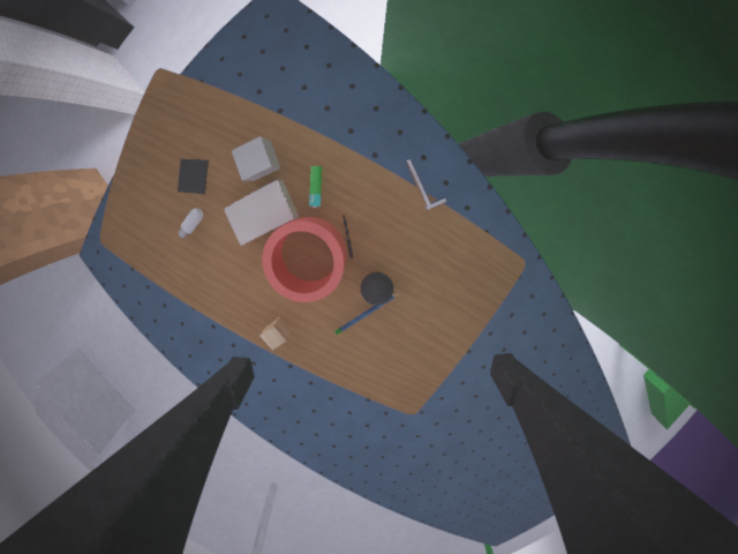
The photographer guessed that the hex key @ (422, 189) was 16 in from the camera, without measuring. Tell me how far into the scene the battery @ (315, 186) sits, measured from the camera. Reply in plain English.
Approximately 13.9 in.

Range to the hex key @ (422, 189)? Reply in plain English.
Approximately 14.2 in.

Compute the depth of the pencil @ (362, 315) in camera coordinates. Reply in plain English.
Looks like 16.2 in.

